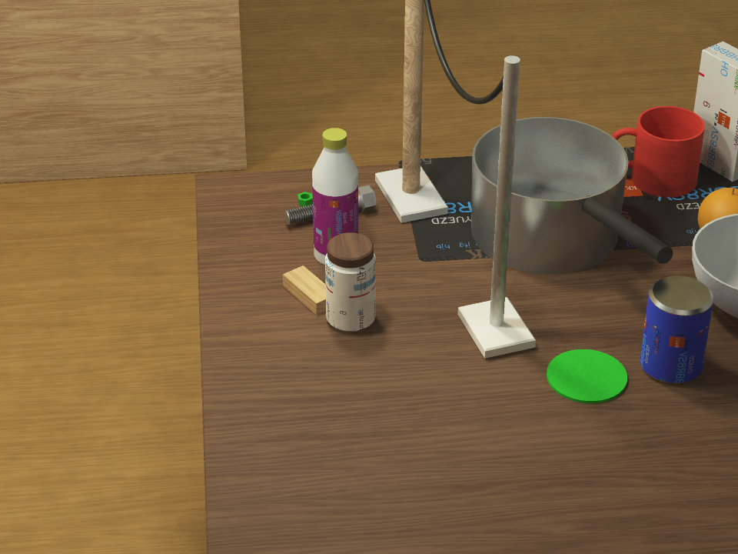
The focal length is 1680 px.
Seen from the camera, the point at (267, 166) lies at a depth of 3.5 m.
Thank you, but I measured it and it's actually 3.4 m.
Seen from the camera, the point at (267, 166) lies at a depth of 3.4 m.
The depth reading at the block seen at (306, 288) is 2 m.
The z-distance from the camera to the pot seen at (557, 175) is 2.2 m.
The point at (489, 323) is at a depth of 2 m.
